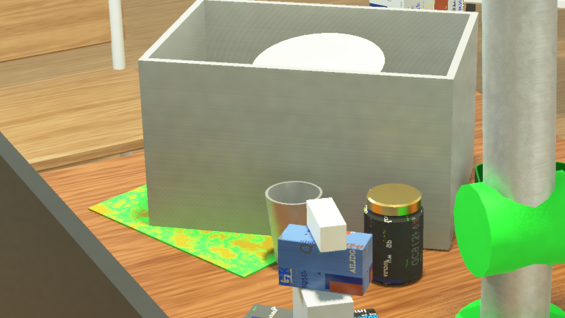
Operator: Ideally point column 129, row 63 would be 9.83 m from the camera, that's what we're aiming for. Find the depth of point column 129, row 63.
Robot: 4.7 m
